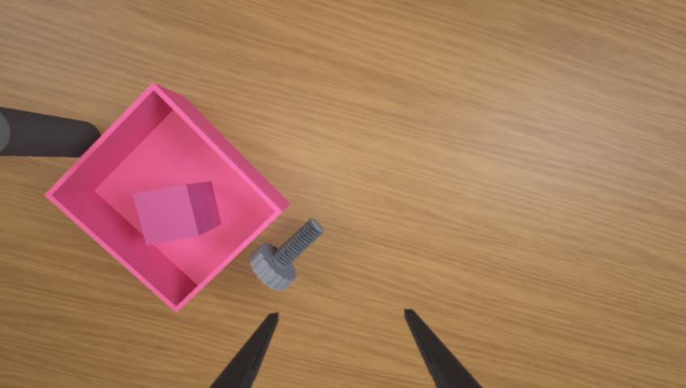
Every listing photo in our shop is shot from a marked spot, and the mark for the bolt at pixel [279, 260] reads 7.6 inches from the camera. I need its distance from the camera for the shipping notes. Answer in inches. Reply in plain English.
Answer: The answer is 7.6 inches.
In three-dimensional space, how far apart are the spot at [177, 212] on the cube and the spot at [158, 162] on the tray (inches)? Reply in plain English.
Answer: Straight line: 2.3 inches.
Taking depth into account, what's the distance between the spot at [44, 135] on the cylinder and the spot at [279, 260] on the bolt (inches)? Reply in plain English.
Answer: Straight line: 6.5 inches.
